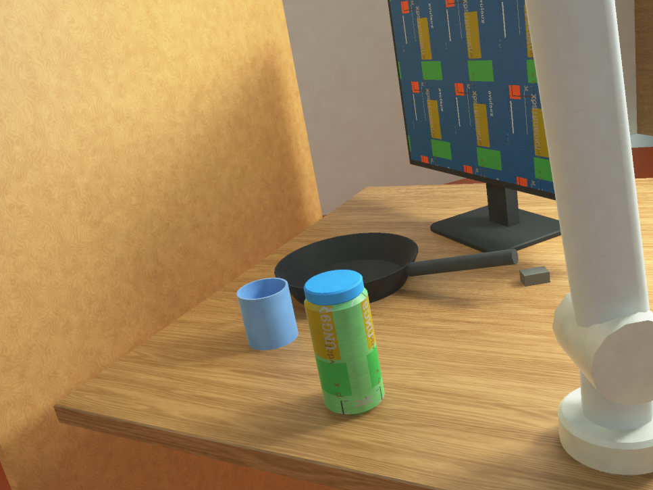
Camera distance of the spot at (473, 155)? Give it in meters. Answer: Approx. 1.222 m
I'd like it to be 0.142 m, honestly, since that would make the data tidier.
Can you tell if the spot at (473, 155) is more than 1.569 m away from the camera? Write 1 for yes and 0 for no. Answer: 0
